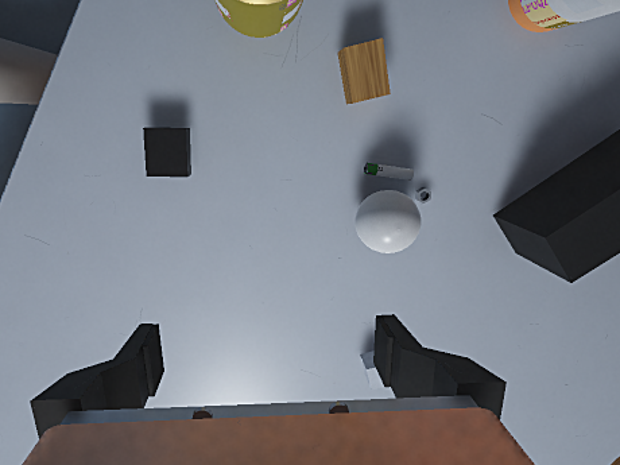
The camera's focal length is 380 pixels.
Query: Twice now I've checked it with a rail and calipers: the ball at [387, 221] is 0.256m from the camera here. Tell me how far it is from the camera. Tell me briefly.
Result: That's given as 0.256m.
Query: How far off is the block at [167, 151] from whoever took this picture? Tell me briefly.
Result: 0.25m from the camera.
